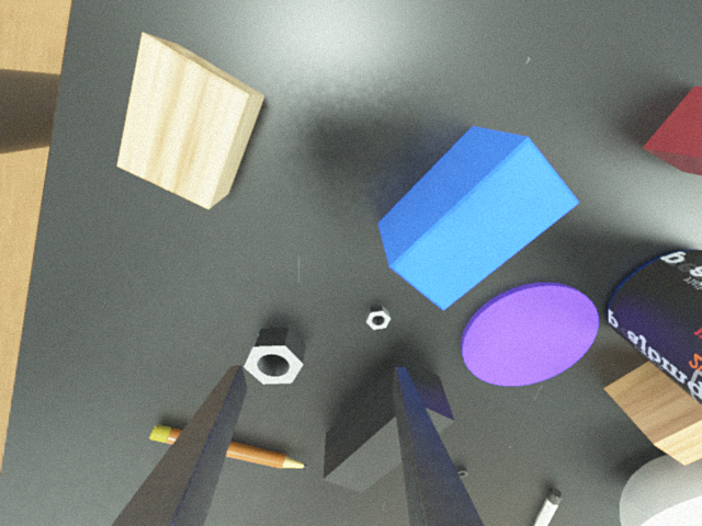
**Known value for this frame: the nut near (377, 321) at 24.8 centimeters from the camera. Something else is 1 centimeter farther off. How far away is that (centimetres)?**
25.8 centimeters

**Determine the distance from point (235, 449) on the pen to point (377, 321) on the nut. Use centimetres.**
approx. 22.2 centimeters

